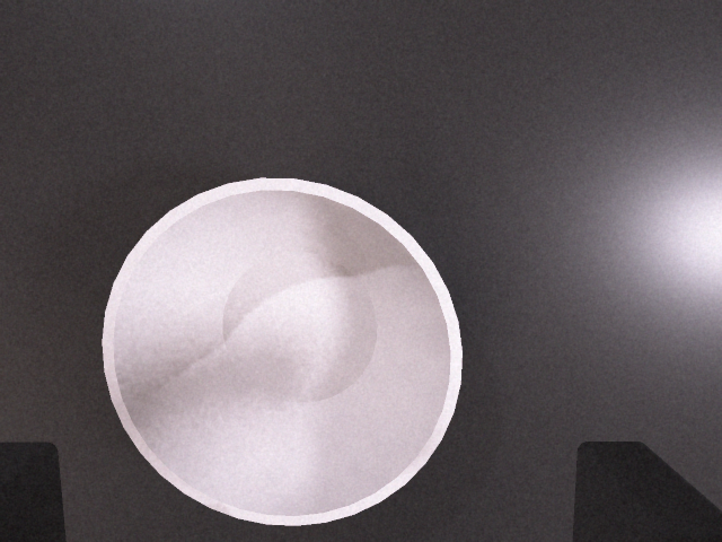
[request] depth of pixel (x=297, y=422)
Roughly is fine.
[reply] Maybe 17 cm.
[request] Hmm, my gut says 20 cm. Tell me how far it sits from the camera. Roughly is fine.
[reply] It's about 17 cm away.
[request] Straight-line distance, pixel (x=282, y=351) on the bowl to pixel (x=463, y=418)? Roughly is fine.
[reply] Straight line: 6 cm.
